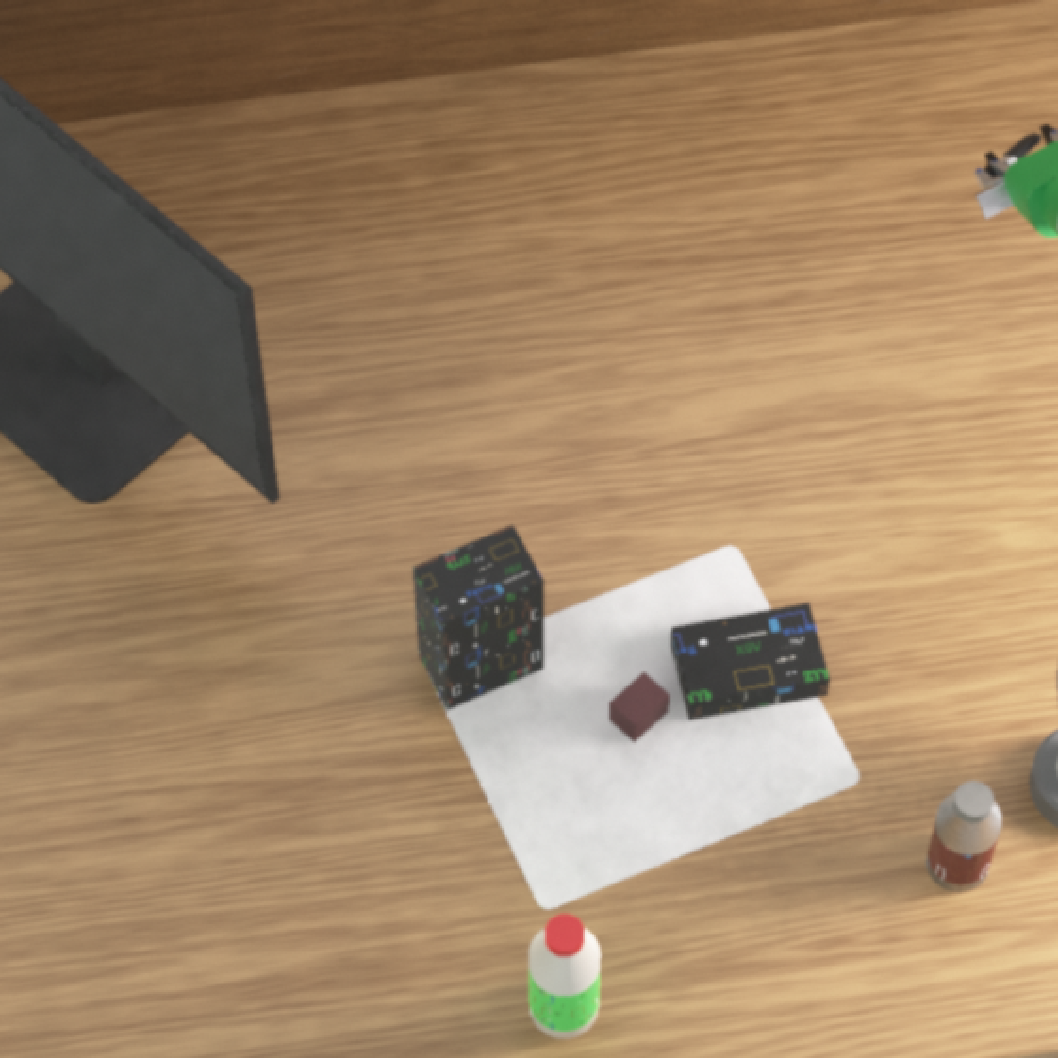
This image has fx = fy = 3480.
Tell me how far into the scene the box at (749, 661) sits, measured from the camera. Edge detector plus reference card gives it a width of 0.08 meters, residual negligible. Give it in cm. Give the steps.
Actual span = 8.0 cm (as stated)
Edges: (741, 616), (758, 707)
Apparent span = √((758 − 741)² + (707 − 616)²) = 93 px
Depth = focal length × actual span / apparent span = 3480 × 8.0 / 93 = 299.4 cm
